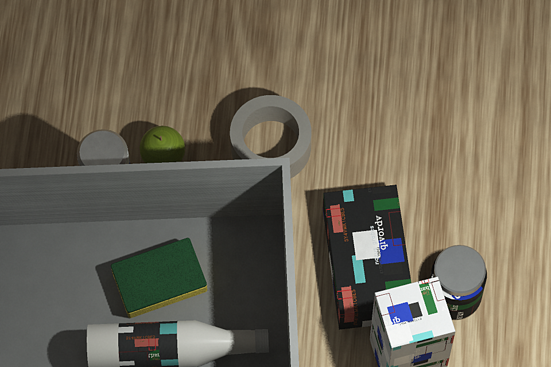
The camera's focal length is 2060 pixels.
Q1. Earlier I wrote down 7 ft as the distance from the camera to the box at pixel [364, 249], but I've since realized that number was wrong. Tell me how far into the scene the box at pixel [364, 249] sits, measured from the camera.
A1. 8.7 ft

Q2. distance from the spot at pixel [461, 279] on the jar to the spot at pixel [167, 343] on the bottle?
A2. 1.3 ft

